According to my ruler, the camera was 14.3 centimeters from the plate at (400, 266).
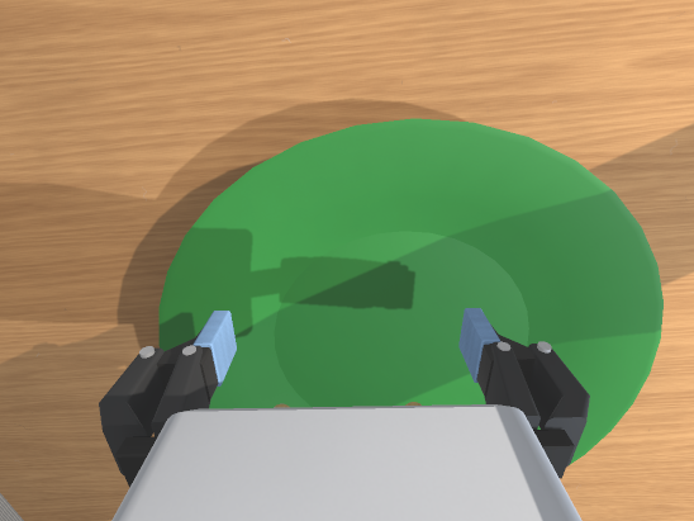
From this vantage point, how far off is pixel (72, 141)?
roughly 12.9 centimeters
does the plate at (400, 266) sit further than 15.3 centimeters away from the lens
nope
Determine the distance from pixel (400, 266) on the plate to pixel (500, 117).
roughly 6.7 centimeters
